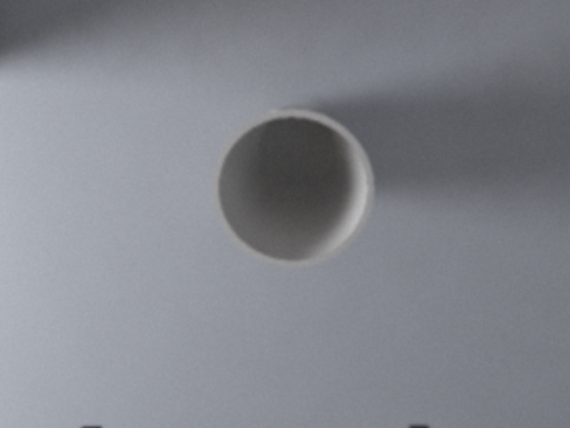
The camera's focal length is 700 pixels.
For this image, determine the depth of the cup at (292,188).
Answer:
around 38.8 cm
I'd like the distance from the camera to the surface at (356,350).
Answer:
around 42 cm
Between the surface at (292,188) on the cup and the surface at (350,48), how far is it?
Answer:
around 8.1 cm
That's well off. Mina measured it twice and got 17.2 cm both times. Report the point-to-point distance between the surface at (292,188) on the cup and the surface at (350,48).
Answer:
17.2 cm
